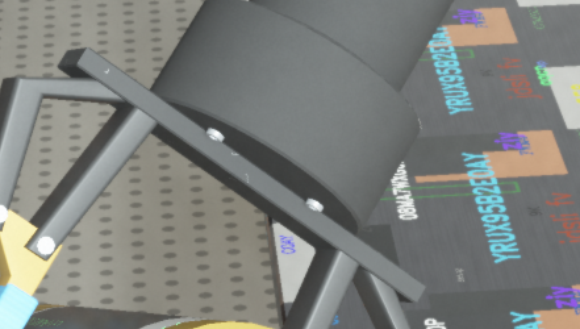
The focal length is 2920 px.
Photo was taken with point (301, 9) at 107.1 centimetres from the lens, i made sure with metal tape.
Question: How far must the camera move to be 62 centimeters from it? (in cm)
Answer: Going by the figure you gave, it's 45.1 centimeters.

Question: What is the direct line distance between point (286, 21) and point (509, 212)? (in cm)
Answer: I get 128.7 centimeters.

